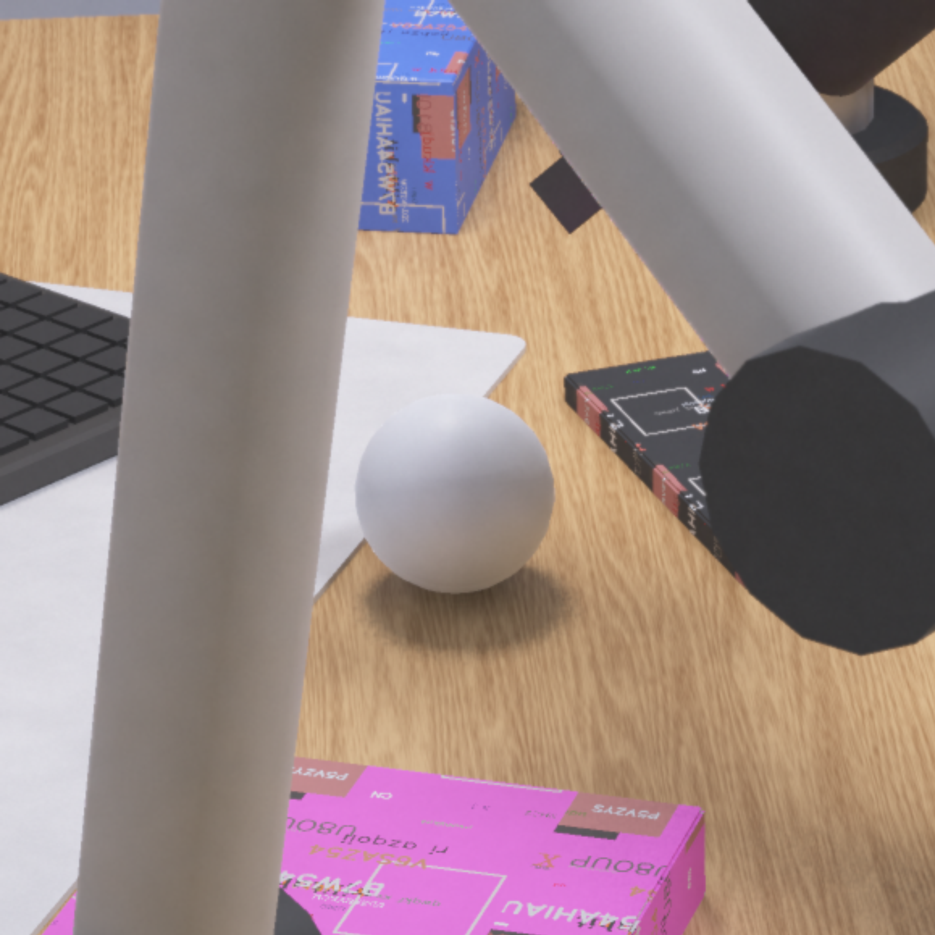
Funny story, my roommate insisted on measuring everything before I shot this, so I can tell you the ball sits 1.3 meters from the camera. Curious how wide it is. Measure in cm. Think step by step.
Depth = 130.0 cm (your figure)
Opposite edges: (356, 493), (553, 493)
Size in pixels = 553 - 356 = 197 px
Focal length: about 5110 px
Actual size = depth * size in pixels / focal length = 130.0 * 197 / 5110 = 5.0 cm
